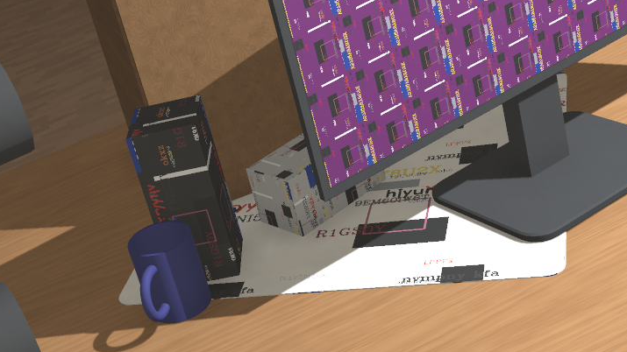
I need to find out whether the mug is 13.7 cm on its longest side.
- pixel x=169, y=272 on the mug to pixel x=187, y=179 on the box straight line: 9.6 cm.
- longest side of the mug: 10.4 cm.
